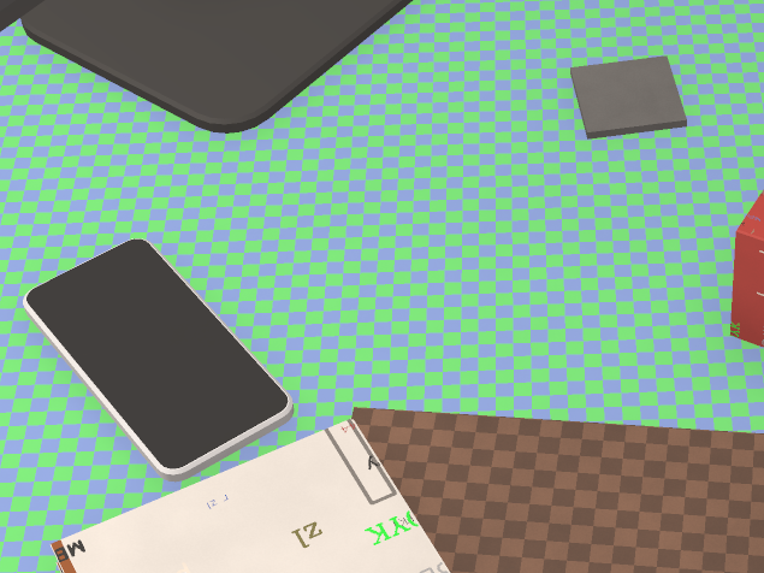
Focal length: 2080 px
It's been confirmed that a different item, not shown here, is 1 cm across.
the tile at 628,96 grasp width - 5.2 cm
